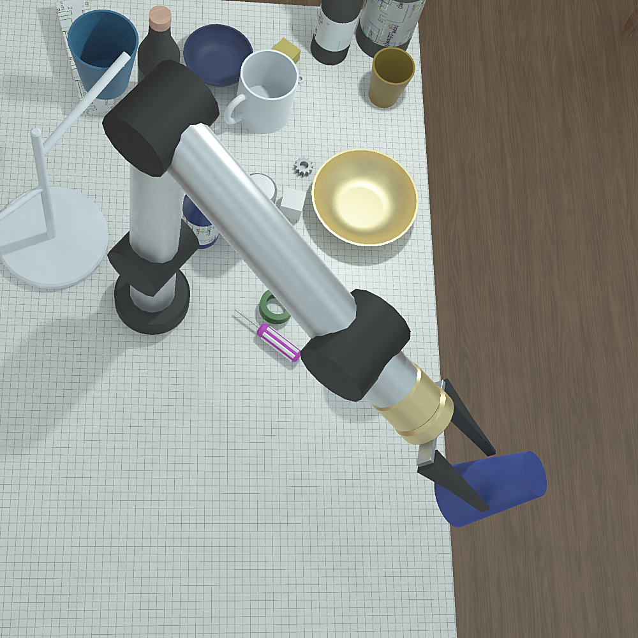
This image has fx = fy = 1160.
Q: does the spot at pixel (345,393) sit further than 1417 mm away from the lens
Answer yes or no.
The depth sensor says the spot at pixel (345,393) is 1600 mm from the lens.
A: yes
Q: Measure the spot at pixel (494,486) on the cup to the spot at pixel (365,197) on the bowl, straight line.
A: I get 780 mm.
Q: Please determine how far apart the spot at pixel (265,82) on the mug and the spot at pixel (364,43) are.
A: It comes to 230 mm.
